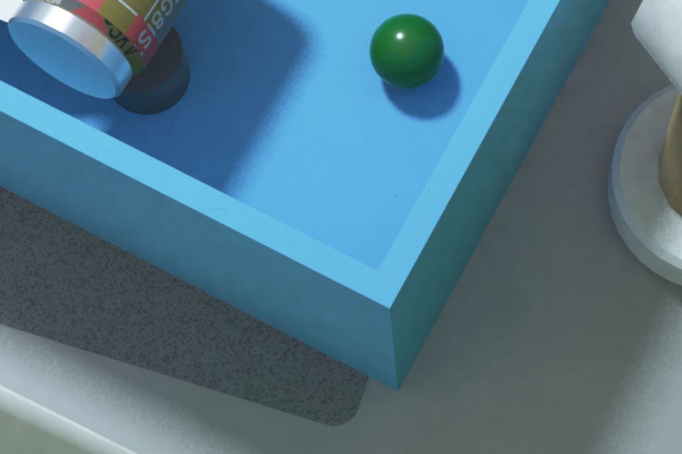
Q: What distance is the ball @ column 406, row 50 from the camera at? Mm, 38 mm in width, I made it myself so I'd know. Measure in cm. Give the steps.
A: Real size ≈ 3.8 cm, as given
Opposite edges: (369, 50), (443, 50)
Size in pixels = 443 - 369 = 74 px
Focal length ≈ 1790 px
Distance from the camera = focal length × real size / size in pixels = 1790 × 3.8 / 74 = 91.9 cm
